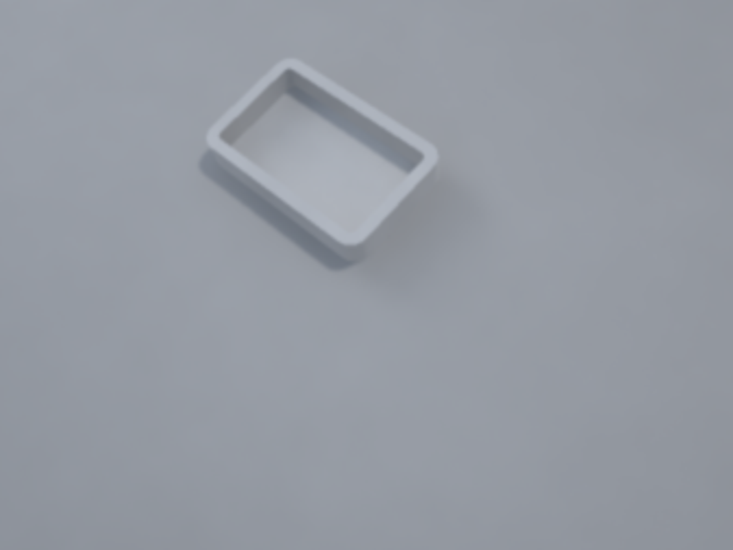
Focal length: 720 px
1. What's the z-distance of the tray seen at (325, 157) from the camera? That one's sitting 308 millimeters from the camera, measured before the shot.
308 millimeters
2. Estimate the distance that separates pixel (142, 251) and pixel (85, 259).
around 25 millimeters
